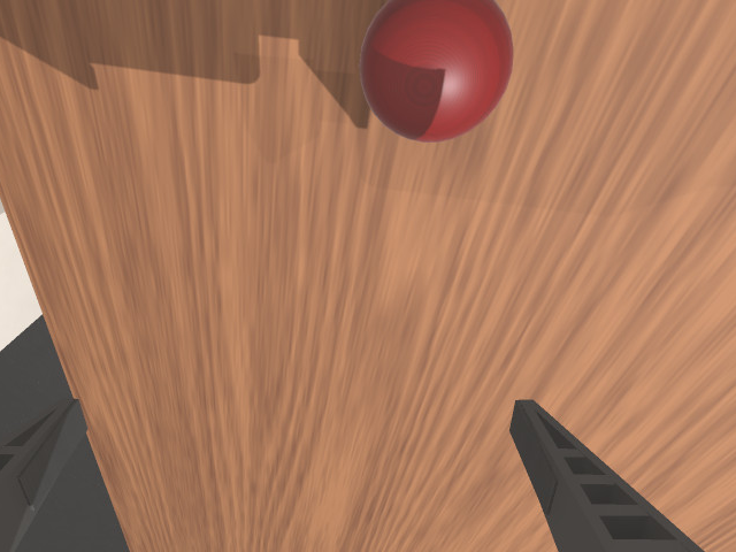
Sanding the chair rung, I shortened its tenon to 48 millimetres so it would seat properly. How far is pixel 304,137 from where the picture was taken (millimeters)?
About 185 millimetres.
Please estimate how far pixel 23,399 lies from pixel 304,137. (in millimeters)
About 2460 millimetres.
